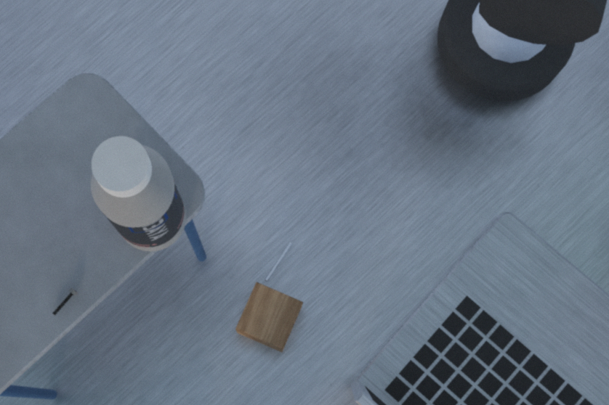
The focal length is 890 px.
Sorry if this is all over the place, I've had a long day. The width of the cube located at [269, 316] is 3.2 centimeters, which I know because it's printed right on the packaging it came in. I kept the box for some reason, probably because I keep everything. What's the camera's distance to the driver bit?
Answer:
roughly 59 centimeters
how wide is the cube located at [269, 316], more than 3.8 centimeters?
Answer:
no
